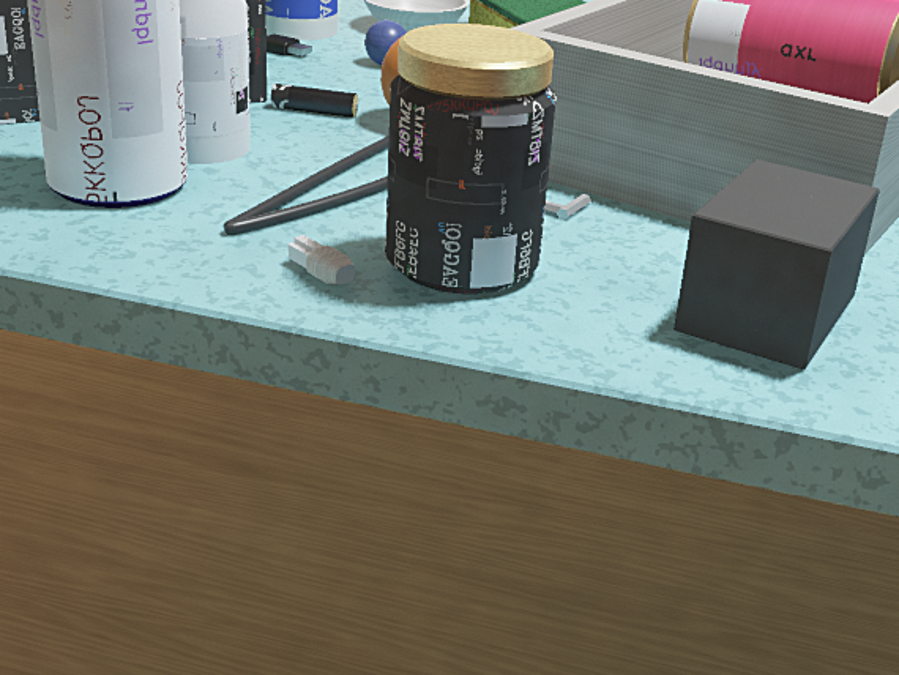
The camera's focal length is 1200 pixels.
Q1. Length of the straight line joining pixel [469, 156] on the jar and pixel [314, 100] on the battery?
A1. The distance is about 253 millimeters.

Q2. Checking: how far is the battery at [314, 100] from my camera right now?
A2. Roughly 703 millimeters from the viewpoint.

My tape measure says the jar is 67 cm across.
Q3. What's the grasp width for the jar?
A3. I think there's been a mix-up: it looks like 67 millimeters, not 67 cm.

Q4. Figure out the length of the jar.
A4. Roughly 114 millimeters.

